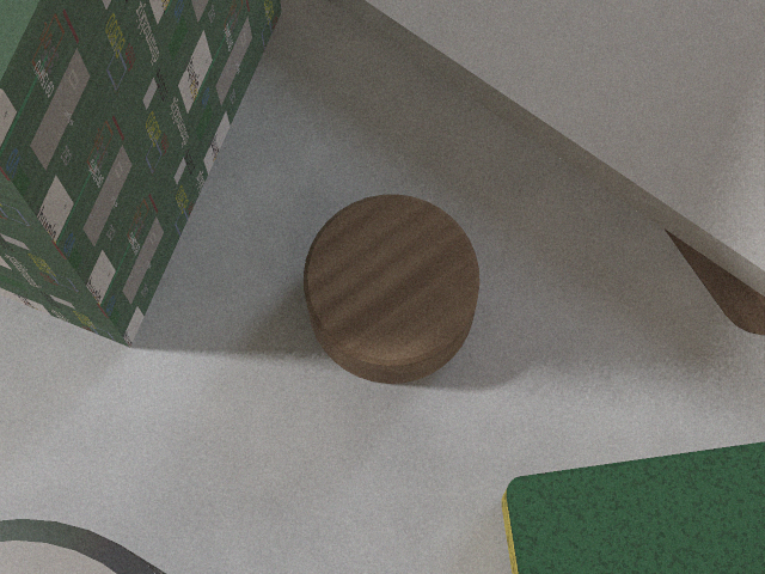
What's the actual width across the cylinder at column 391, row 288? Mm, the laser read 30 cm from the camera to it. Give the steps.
Distance from the camera = 30.0 cm (given)
Opposite edges: (304, 288), (478, 288)
Size in the image = 478 - 304 = 174 px
Focal length ≈ 1770 px
Real size = distance from the camera × size in the image / focal length = 30.0 × 174 / 1770 = 2.9 cm
